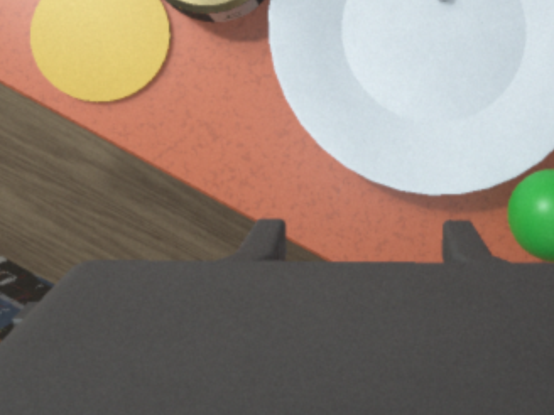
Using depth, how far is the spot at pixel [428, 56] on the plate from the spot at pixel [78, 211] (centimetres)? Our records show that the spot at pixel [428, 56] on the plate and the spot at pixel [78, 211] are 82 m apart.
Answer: That 82 m doesn't fit this picture. I'd estimate 81.8 centimetres.
